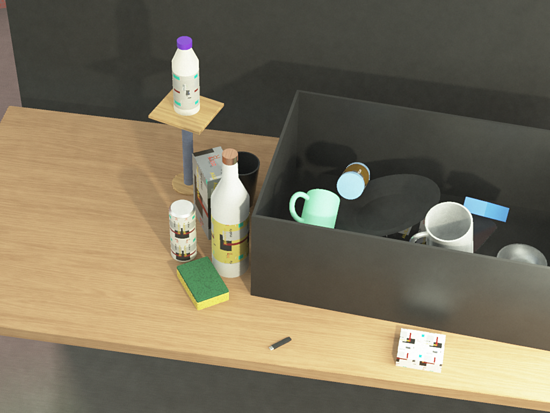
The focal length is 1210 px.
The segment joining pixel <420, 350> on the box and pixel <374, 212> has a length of 1 foot.
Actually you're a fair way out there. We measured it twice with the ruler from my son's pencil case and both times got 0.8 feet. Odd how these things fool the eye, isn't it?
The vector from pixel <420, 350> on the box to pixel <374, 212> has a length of 0.8 feet.
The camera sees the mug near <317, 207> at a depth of 6.1 feet.
